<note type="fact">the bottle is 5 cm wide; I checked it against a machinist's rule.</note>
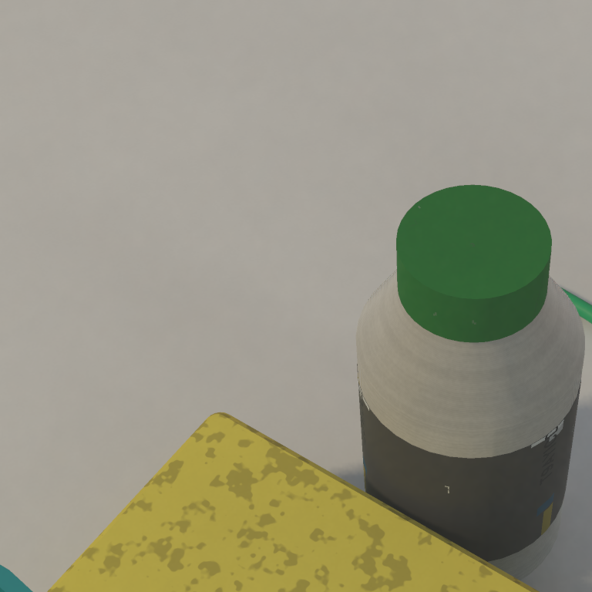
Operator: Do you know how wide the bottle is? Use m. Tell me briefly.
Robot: 0.05 m
